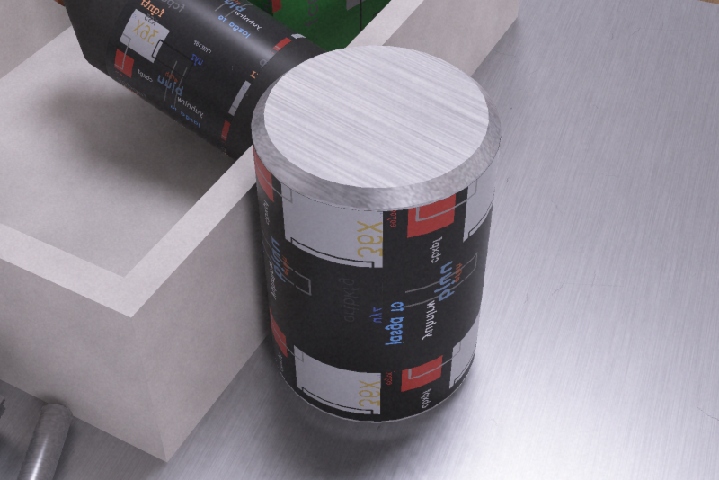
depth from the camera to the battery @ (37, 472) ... 337 millimeters
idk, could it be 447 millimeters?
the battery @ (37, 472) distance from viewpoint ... 337 millimeters
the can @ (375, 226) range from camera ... 288 millimeters
